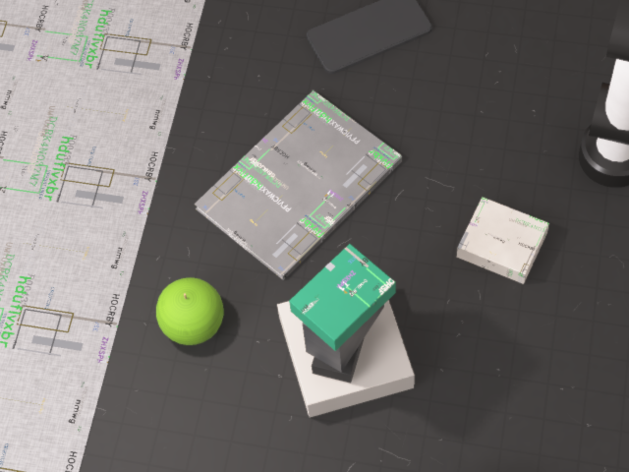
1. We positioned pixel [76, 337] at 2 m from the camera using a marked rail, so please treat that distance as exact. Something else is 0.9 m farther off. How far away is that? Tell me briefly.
That would be 2.9 m.
